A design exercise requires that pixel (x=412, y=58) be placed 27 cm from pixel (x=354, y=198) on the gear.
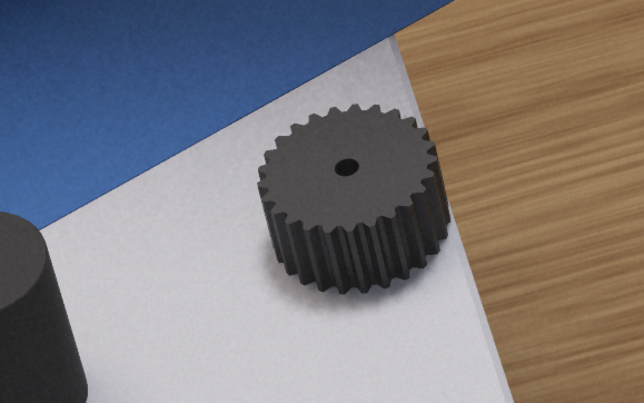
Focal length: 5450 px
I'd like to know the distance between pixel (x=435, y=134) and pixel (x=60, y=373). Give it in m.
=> Close to 1.02 m.
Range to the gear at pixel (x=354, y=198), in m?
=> Estimated at 1.34 m.
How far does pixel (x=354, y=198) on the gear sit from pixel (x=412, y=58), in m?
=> 1.03 m or so.
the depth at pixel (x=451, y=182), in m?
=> 2.31 m or so.
